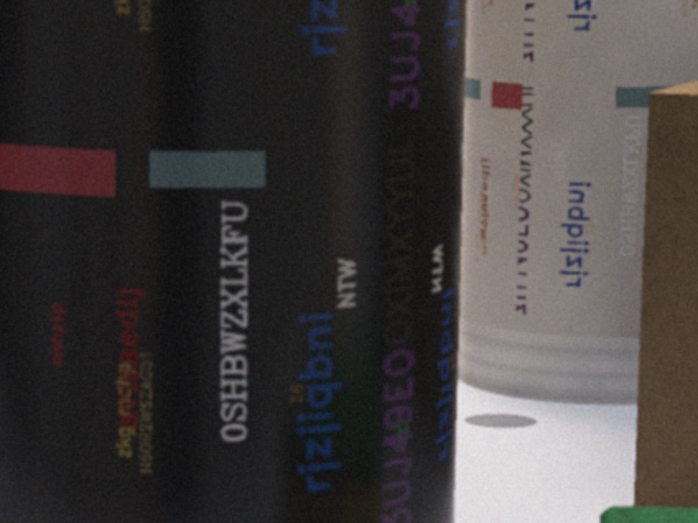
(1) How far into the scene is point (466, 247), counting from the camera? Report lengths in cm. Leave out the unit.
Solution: 55.8
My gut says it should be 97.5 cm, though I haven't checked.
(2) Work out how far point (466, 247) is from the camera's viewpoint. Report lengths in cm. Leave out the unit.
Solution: 55.8
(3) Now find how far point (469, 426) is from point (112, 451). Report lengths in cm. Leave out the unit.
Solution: 19.5
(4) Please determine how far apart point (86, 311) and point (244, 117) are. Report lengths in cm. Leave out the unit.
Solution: 3.4
